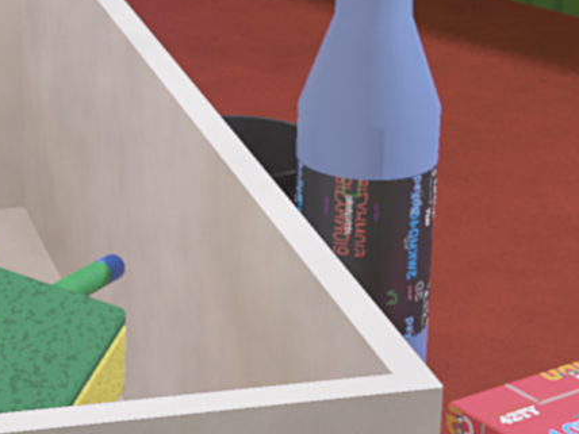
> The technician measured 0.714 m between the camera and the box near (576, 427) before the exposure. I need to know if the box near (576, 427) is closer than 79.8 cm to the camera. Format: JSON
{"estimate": true}
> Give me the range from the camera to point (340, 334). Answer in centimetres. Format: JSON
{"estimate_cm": 51.7}
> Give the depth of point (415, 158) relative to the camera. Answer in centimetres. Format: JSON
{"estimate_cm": 73}
